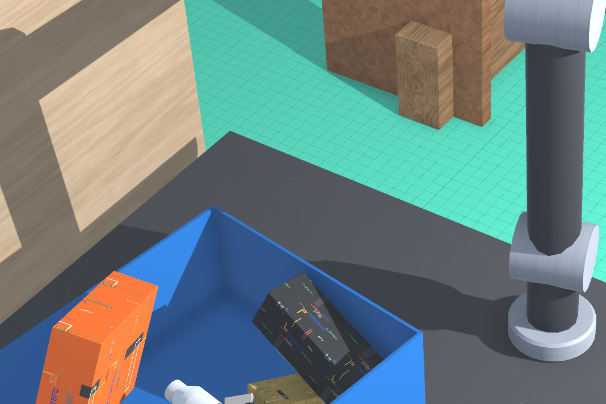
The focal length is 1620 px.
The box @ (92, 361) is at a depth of 1.96 m.
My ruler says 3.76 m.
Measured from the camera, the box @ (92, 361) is 3.76 m away.
